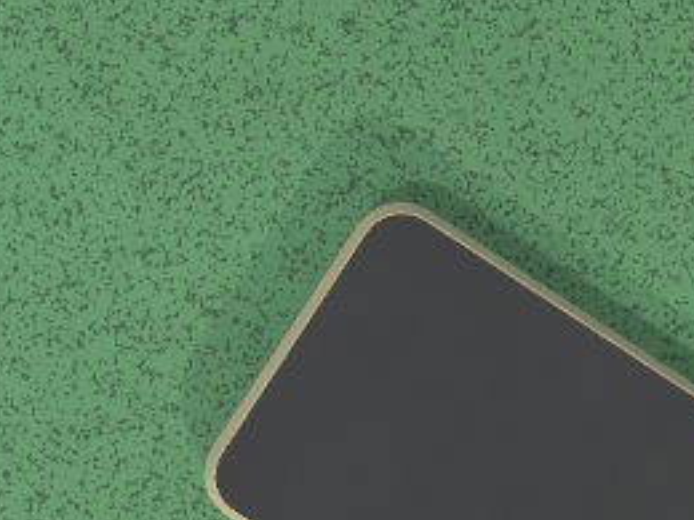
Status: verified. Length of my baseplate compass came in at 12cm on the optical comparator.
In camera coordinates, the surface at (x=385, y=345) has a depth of 25cm.
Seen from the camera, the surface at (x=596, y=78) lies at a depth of 26cm.
